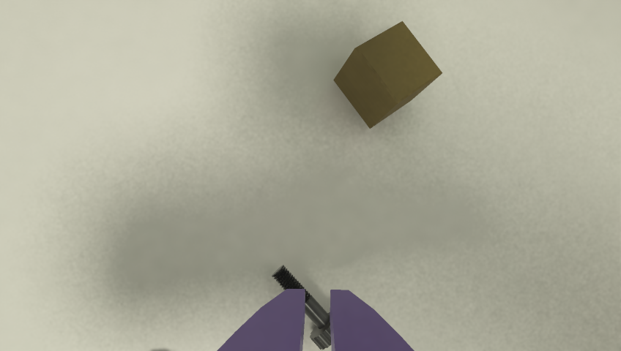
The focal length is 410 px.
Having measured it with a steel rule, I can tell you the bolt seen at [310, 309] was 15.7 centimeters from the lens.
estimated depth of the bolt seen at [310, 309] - 15.7 centimeters
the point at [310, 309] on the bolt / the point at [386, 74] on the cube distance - 10.1 centimeters
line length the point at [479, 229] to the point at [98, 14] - 20 centimeters
